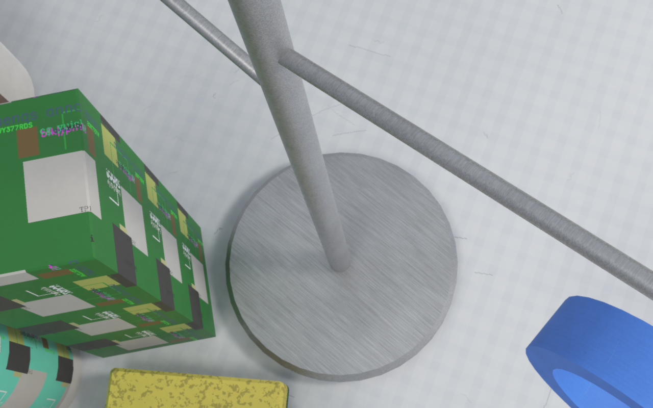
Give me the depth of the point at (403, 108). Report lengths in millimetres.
561 millimetres.

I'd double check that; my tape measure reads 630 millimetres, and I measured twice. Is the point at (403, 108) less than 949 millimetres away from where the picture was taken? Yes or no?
Yes.

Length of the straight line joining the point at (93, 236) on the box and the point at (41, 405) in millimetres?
227 millimetres.

